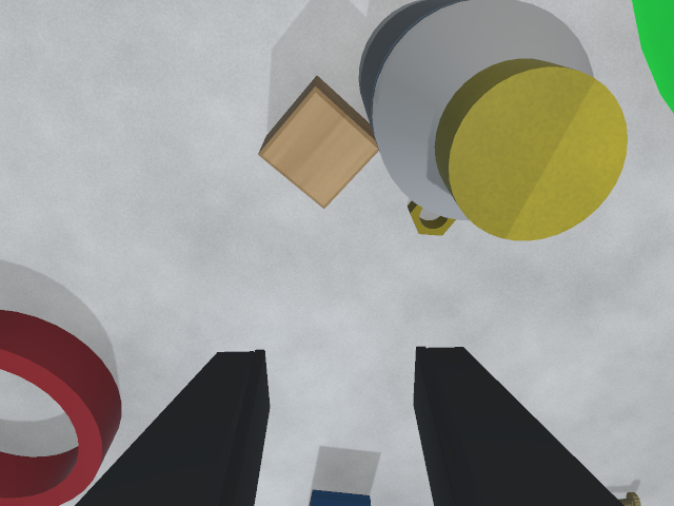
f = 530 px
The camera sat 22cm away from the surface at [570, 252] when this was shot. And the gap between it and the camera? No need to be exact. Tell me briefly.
22cm from the camera.
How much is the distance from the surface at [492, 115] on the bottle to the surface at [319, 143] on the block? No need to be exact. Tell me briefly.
Straight line: 9cm.
